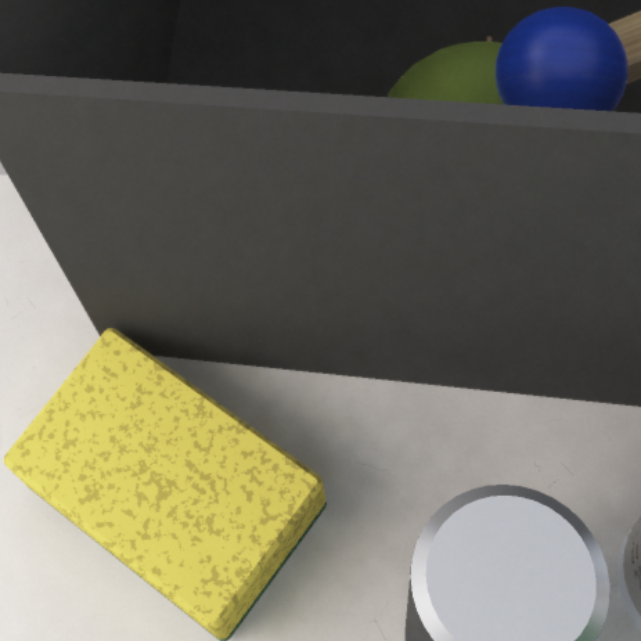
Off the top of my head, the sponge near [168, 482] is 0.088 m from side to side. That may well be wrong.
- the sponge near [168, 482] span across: 0.066 m
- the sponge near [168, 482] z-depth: 0.499 m
